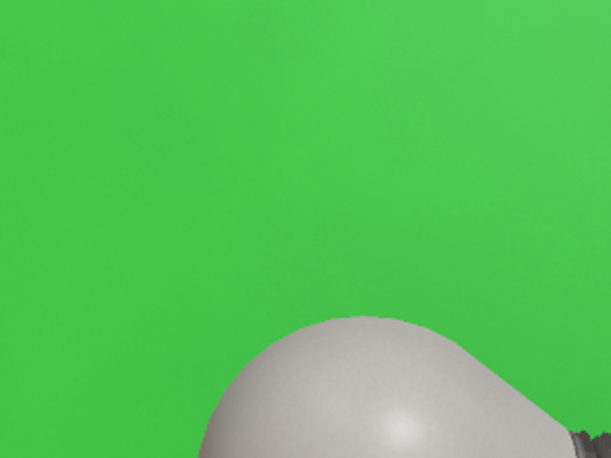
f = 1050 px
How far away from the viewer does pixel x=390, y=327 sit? It's roughly 17.9cm from the lens.
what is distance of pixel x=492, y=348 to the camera 21.9cm, roughly.
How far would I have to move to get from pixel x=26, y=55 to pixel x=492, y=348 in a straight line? 11.9cm
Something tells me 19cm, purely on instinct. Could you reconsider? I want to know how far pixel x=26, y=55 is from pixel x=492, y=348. Approximately 11.9cm.
